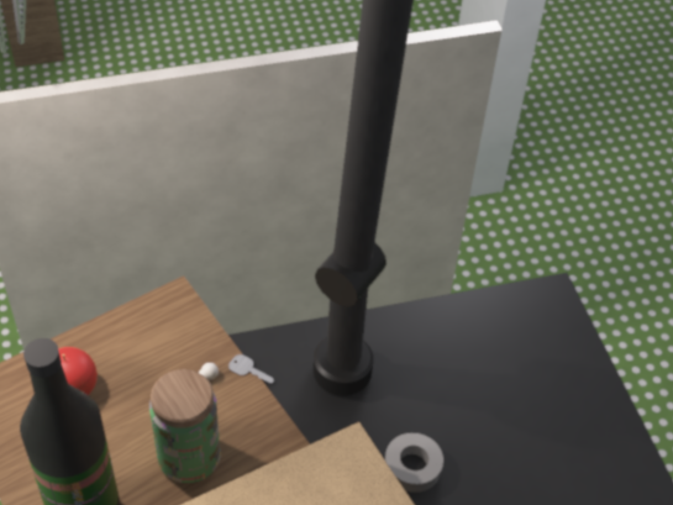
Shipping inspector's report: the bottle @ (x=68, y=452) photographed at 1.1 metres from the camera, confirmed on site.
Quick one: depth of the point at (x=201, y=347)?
1.44 metres.
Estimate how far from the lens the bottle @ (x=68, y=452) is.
1.1 metres.
